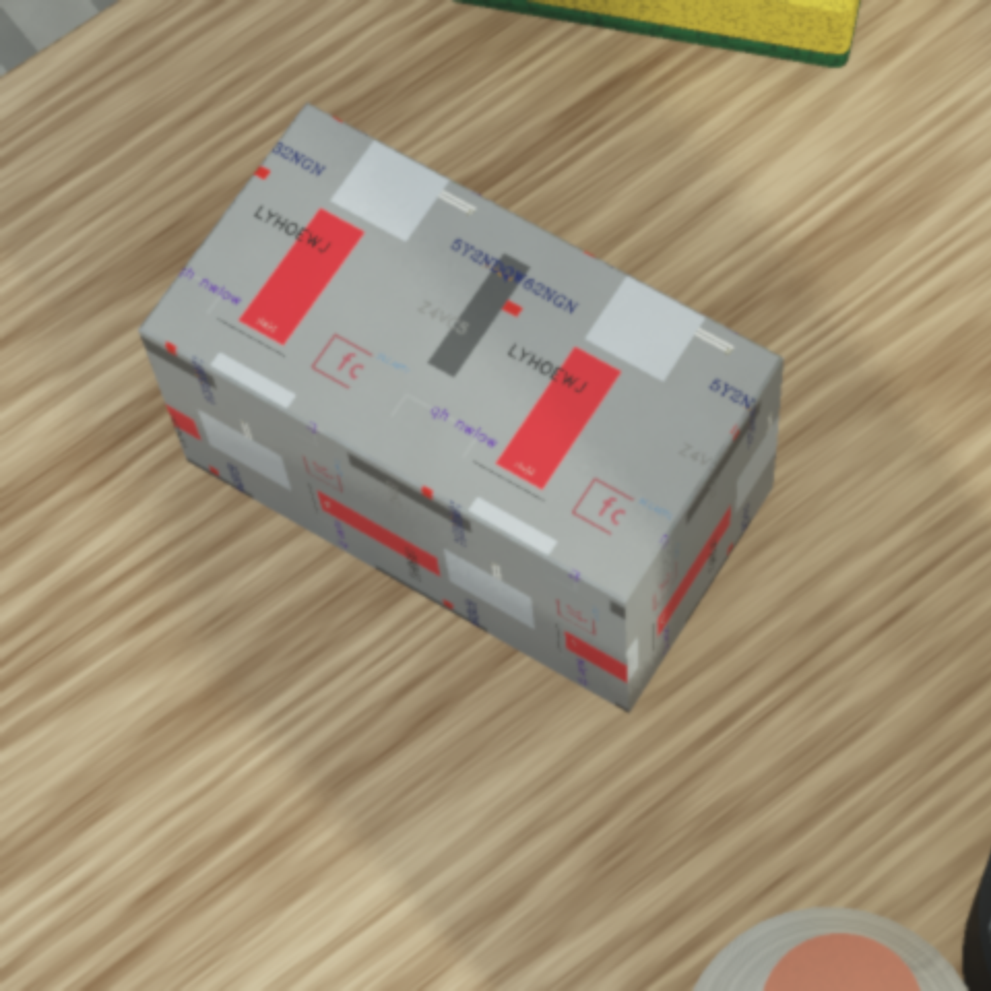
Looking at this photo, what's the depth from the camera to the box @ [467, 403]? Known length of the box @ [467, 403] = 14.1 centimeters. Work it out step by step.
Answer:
Real size ~ 14.1 cm (as stated)
Edges: (202, 248), (732, 550)
Size in the image = sqrt((732 - 202)**2 + (550 - 248)**2) = 610 px
Focal length ~ 2950 px
Distance from the camera = focal length * real size / size in the image = 2950 * 14.1 / 610 = 68.2 cm
